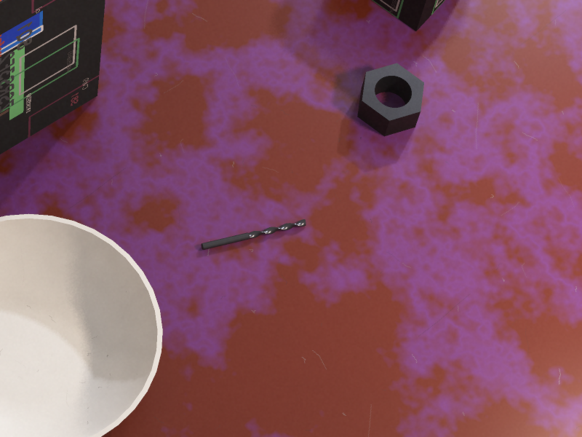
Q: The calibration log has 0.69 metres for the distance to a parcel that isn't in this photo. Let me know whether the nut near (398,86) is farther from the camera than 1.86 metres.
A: no
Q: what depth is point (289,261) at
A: 1.31 metres
